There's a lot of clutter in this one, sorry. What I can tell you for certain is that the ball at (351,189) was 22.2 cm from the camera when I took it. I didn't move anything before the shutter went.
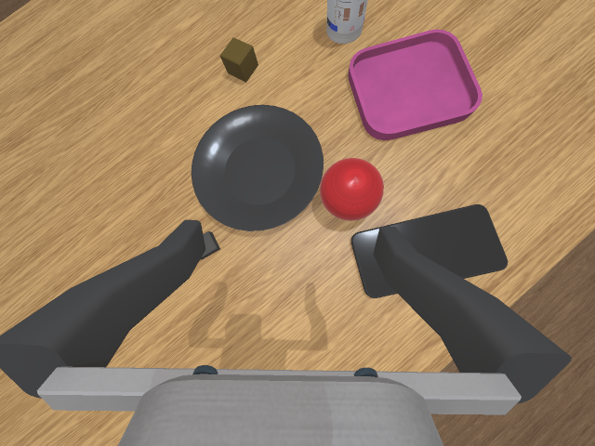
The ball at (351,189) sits 22.2 cm from the camera.
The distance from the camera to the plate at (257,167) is 30.1 cm.
